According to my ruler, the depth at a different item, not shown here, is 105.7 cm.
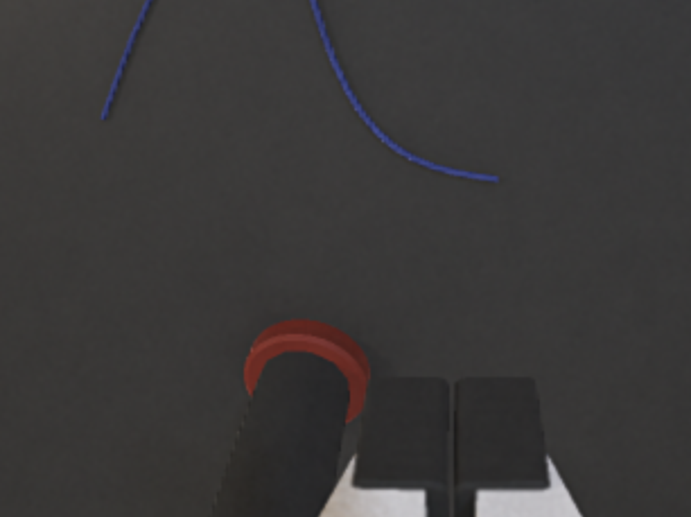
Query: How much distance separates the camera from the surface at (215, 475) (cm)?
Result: It's roughly 55.6 cm from the lens.
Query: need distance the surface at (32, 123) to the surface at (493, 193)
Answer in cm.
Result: I get 30.6 cm.
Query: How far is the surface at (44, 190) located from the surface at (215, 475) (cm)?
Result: Just about 28.3 cm.
